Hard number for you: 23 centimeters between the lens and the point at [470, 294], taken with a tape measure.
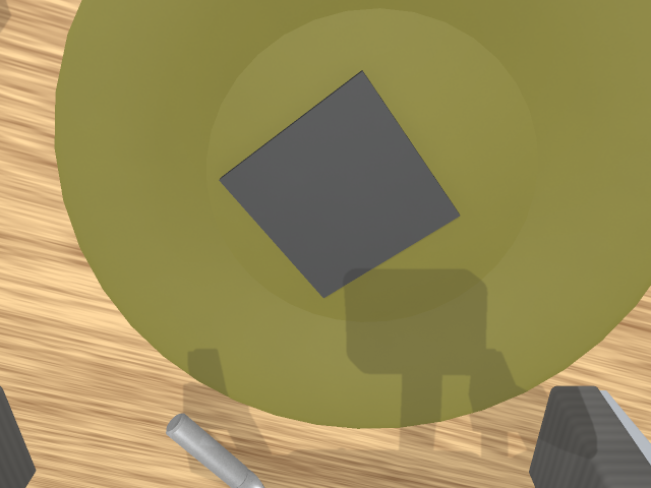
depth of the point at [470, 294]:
23 centimeters
